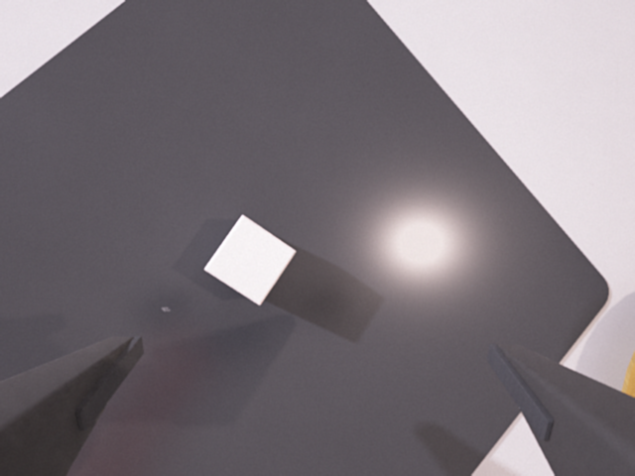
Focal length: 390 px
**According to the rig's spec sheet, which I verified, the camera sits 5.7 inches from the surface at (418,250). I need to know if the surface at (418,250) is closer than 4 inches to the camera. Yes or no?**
No

